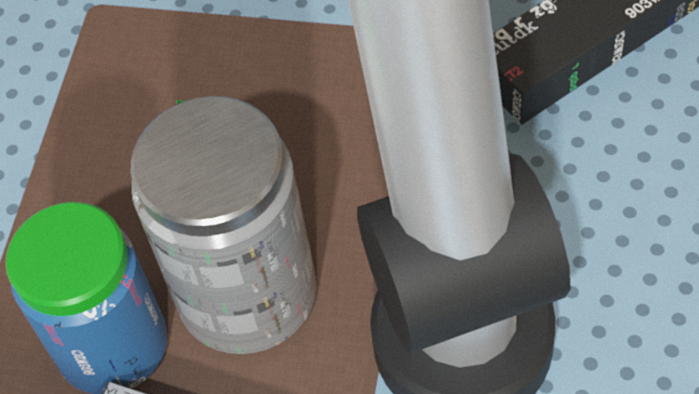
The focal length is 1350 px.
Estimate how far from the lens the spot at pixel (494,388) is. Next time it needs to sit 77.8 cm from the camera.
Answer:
Close to 71.9 cm.
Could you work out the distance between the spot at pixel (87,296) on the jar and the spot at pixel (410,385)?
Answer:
17.9 cm
